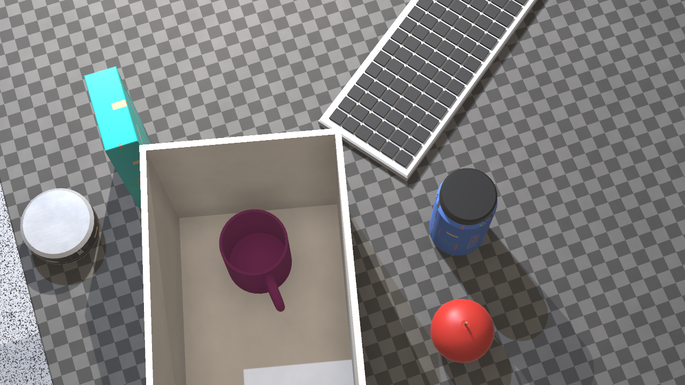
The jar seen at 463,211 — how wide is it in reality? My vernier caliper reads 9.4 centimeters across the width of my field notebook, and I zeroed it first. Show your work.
Distance ≈ 112.2 cm
Edge pixels: (434, 202), (491, 221)
Apparent size = √((491 − 434)² + (221 − 202)²) = 60 px
Focal length ≈ 1040 px
Physical size = distance × apparent size ÷ focal length = 112.2 × 60 ÷ 1040 = 6.5 cm
